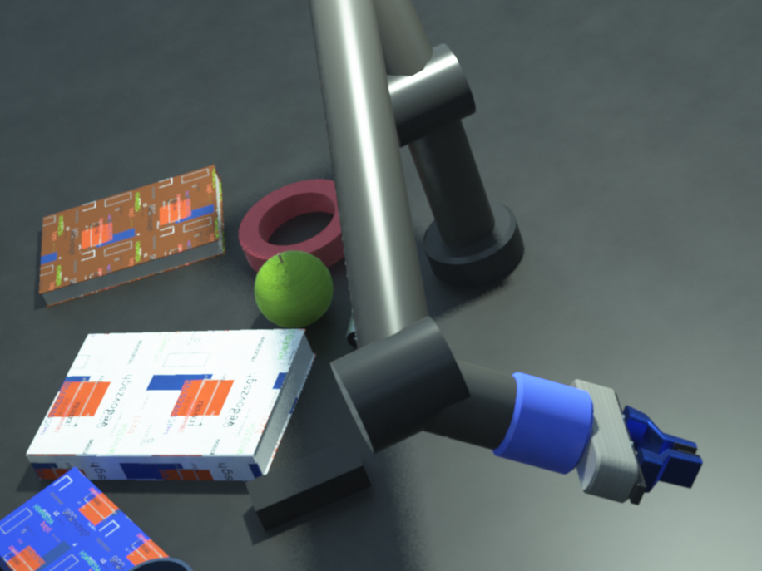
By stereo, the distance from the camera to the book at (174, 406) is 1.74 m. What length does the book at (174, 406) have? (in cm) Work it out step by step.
Distance = 174.0 cm (from the question)
Endpoints: (51, 404), (294, 404)
Span in the image = 294 − 51 = 243 px
Focal length ≈ 2110 px
Physical span = distance × span in the image / focal length = 174.0 × 243 / 2110 = 20.0 cm
